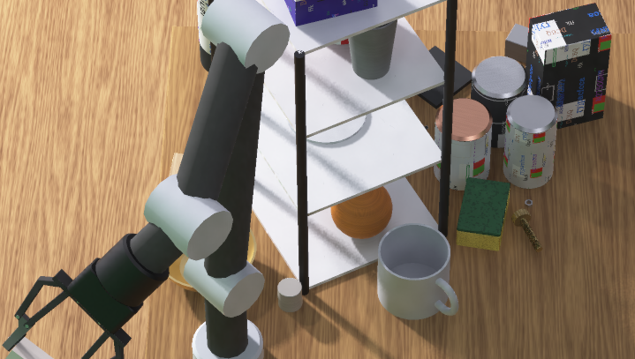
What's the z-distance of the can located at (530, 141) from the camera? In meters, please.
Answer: 3.75 m
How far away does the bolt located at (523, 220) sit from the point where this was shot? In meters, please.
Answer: 3.78 m
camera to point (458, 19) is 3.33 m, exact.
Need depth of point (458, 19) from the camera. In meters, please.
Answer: 3.33 m
